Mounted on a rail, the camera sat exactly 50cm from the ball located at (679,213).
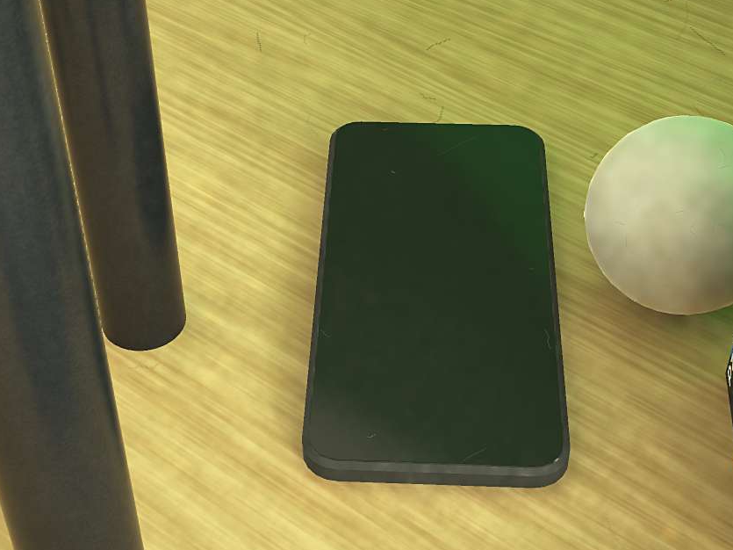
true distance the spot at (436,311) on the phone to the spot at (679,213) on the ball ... 10.1cm
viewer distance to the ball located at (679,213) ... 50cm
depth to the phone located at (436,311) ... 53.8cm
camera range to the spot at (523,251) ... 56.2cm
